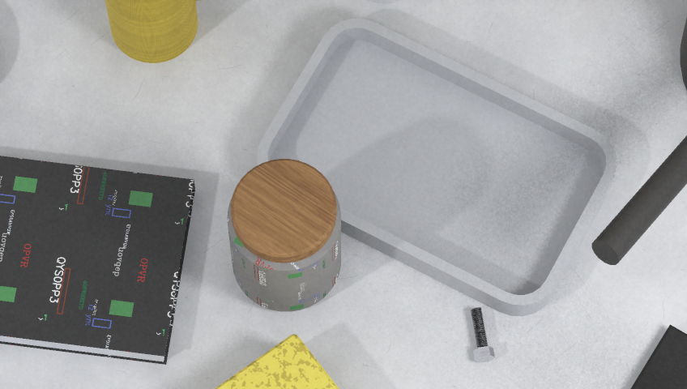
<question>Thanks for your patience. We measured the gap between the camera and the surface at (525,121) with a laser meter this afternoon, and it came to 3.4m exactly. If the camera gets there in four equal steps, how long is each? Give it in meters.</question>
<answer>0.85m.</answer>
